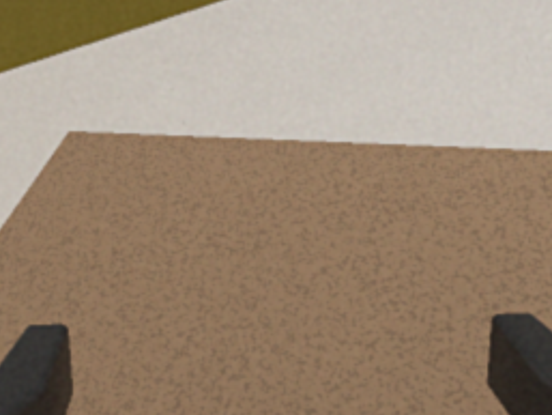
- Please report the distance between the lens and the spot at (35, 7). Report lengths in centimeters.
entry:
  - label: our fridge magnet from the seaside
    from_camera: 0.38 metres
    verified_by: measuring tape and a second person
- Maybe 192.8 centimetres.
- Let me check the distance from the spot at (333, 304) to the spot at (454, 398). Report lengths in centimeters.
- It's about 3.3 centimetres.
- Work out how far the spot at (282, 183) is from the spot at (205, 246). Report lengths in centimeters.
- I'd say 2.8 centimetres.
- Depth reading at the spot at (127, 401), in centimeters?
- Approximately 16.1 centimetres.
